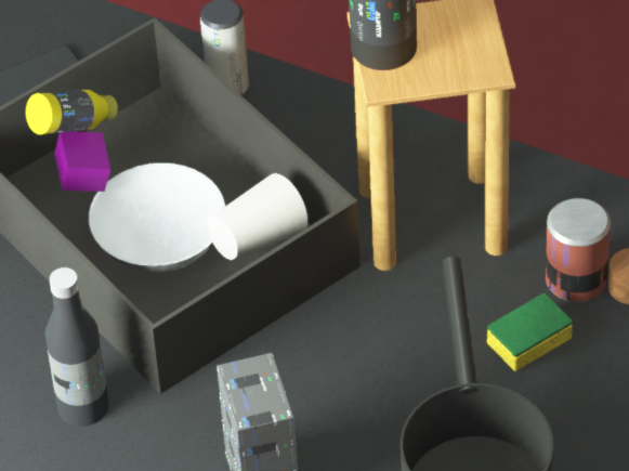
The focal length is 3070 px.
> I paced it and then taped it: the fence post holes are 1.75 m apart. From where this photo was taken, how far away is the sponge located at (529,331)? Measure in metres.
Roughly 3.58 m
